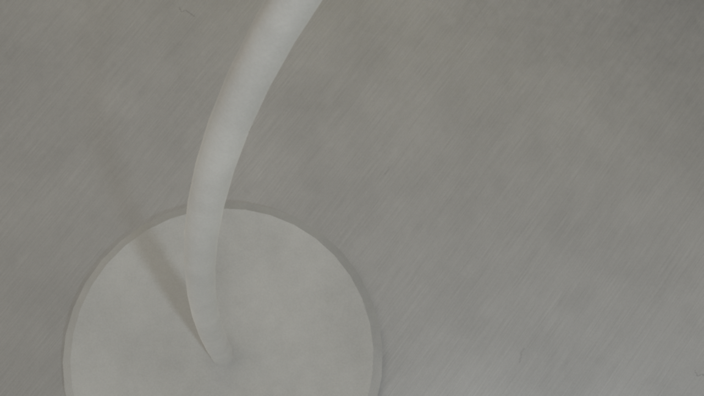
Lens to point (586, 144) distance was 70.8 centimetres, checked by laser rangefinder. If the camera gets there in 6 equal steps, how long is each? 11.8 centimetres
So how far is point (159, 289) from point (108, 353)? about 4.3 centimetres
